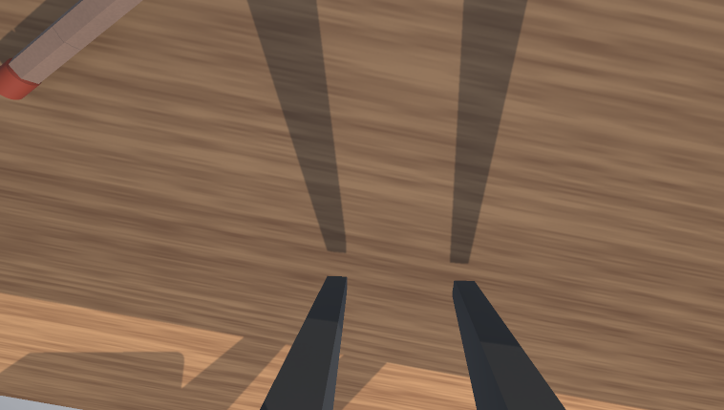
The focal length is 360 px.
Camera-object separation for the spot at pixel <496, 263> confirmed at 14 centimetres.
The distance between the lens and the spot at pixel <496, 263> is 14 centimetres.
